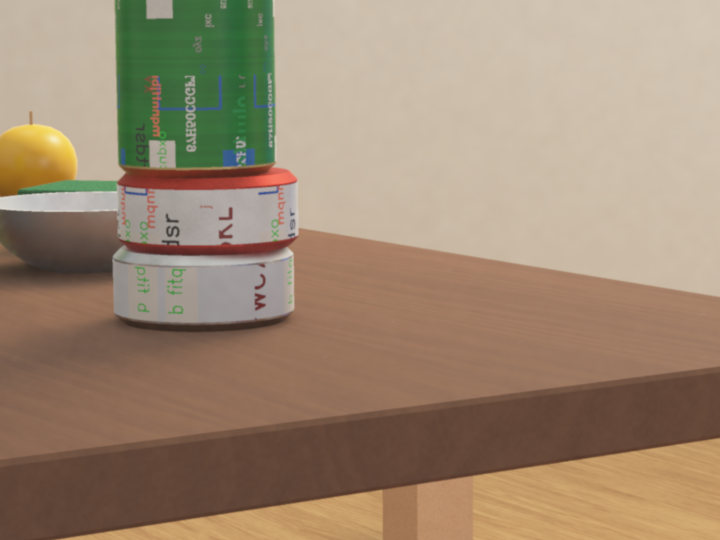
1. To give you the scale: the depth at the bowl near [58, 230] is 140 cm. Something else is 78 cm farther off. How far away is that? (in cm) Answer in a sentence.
That would be 218 cm.
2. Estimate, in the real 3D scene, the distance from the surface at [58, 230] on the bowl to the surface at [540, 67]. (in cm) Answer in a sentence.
A string stretched from the surface at [58, 230] on the bowl to the surface at [540, 67] would measure 426.7 cm.
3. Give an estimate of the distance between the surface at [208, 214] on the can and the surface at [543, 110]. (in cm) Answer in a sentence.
Taking depth into account, the surface at [208, 214] on the can and the surface at [543, 110] are 447.7 cm apart.
